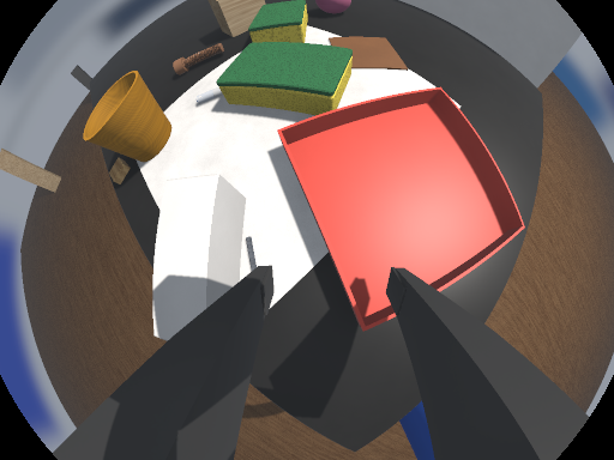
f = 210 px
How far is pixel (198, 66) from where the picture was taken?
8.1 inches

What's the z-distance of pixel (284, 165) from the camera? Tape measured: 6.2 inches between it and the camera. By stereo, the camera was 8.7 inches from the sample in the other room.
6.2 inches

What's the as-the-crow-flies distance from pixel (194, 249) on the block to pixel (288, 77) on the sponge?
5.6 inches

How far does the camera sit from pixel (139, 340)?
30.5 inches

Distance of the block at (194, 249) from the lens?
4 inches

